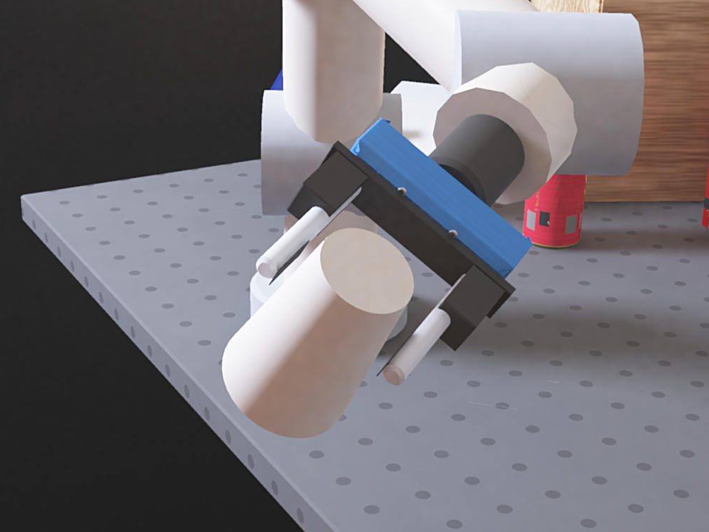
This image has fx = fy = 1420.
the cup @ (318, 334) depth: 638 mm
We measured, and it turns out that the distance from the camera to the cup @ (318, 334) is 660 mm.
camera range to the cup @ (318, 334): 660 mm
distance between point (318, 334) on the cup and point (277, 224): 733 mm
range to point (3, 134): 1780 mm
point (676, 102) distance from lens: 1425 mm
